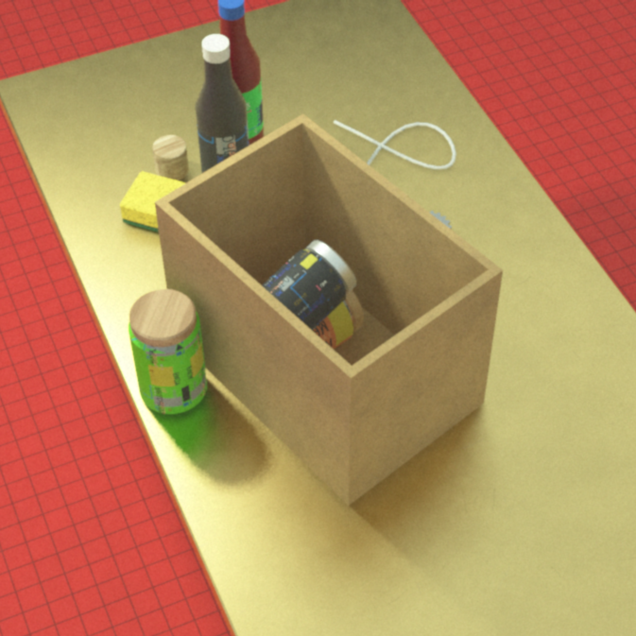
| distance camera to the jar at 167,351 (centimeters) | 144 |
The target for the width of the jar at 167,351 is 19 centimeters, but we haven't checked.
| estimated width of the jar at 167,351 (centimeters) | 7 |
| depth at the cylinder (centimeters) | 172 |
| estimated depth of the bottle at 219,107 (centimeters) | 161 |
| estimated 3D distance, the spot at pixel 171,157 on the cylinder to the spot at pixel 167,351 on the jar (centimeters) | 37 |
